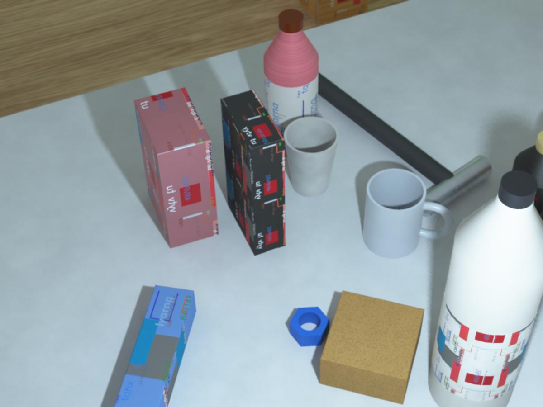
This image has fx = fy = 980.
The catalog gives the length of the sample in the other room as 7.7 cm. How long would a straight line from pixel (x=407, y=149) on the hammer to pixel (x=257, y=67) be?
27.8 cm.
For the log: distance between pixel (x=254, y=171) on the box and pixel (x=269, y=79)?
17.9 cm.
